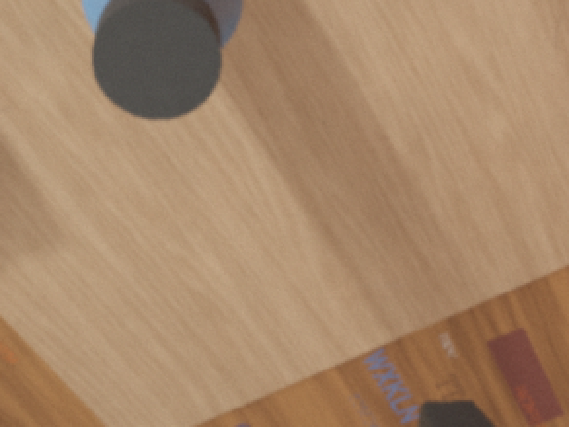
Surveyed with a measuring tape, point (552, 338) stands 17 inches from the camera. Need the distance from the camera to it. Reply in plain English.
The camera is separated from point (552, 338) by 17 inches.

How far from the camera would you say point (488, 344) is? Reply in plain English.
Point (488, 344) sits 17 inches from the camera.

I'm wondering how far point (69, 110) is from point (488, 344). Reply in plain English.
As the crow flies, point (488, 344) to point (69, 110) is 8.8 inches.

